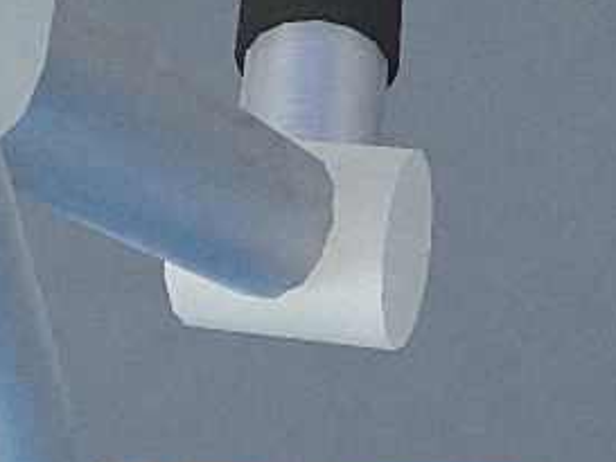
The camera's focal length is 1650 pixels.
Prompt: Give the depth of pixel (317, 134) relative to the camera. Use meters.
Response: Around 0.523 m.

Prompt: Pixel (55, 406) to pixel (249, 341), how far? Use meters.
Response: The distance is about 1.295 m.

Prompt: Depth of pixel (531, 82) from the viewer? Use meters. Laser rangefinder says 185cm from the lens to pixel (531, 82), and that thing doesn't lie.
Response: That's given as 1.85 m.

